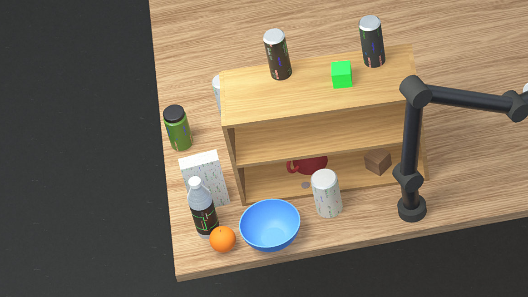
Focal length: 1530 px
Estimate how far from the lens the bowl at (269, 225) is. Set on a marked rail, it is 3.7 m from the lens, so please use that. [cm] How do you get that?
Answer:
Distance ≈ 370.0 cm (given)
There's nothing to calculate: the depth is 370.0 cm.
